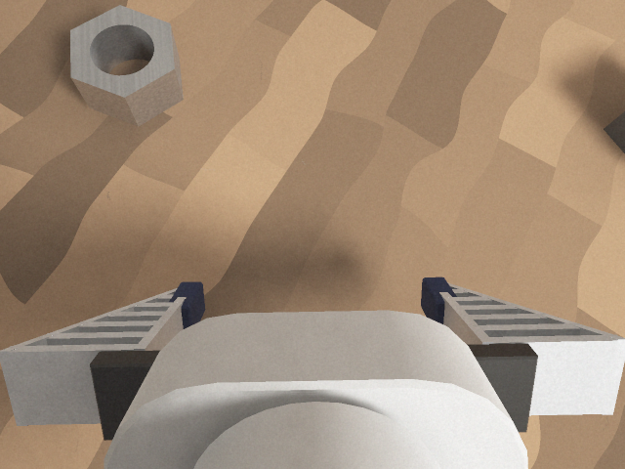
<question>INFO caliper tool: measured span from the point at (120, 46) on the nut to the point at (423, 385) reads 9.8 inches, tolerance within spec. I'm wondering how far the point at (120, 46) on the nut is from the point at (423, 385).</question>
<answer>9.8 inches.</answer>
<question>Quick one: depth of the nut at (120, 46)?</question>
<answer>10.3 inches.</answer>
